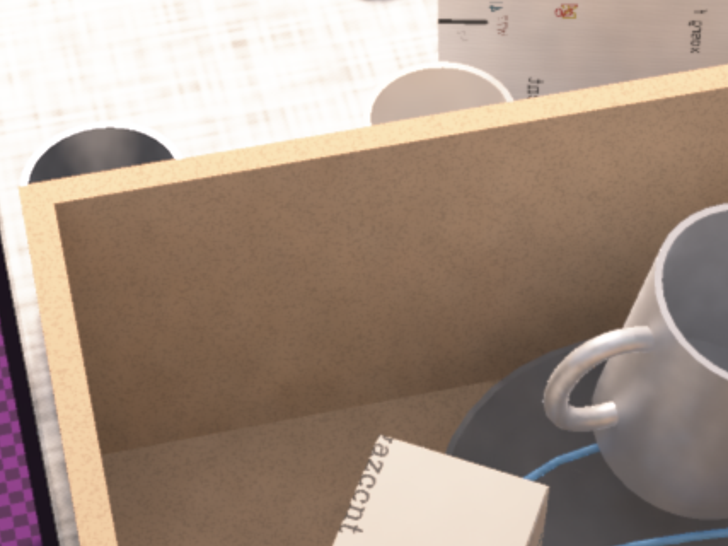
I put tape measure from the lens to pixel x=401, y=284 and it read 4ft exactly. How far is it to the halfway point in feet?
2ft
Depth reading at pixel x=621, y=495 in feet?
4ft
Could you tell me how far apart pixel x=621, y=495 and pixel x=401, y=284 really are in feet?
0.4ft
